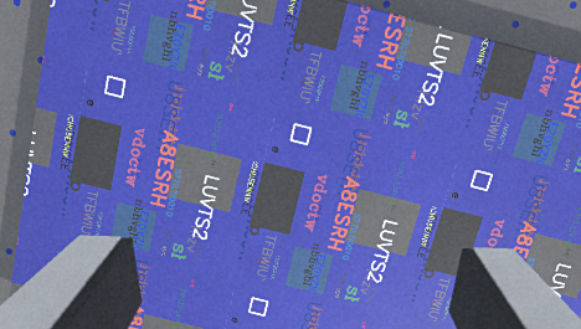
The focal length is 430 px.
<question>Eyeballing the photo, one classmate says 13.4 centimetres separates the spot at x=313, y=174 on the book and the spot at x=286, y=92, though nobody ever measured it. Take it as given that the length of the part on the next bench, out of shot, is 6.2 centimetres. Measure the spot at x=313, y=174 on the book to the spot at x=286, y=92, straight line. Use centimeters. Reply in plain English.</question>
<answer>Going straight from the spot at x=313, y=174 on the book to the spot at x=286, y=92 covers 3.3 centimetres.</answer>
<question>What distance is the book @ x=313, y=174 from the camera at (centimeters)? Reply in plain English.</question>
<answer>The book @ x=313, y=174 is at a depth of 16.6 centimetres.</answer>
